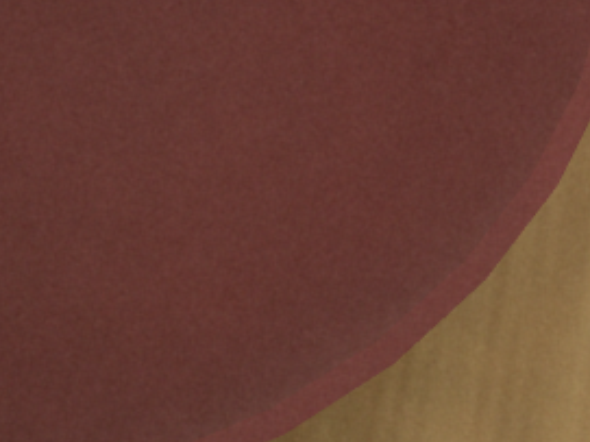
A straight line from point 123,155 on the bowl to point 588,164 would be 8 cm long.
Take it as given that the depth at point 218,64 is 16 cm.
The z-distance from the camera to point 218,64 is 16 cm.
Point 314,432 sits 14 cm from the camera.
